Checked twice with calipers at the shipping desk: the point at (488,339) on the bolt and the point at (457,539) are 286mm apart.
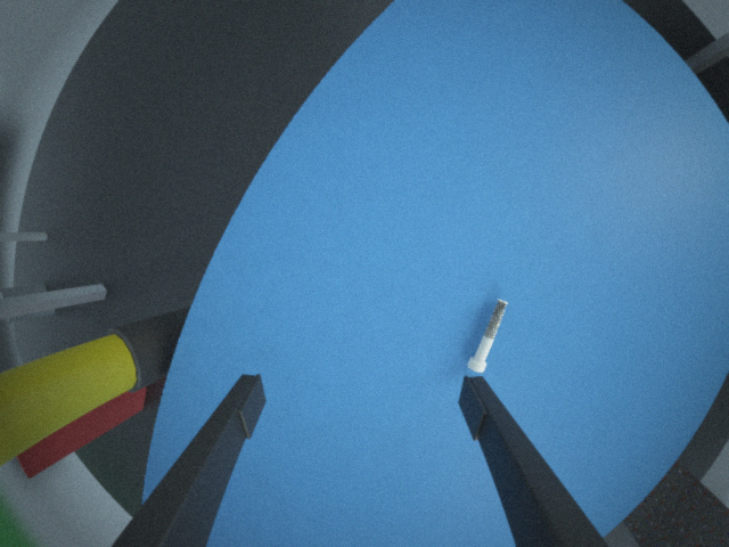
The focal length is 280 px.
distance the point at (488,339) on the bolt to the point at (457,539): 286mm
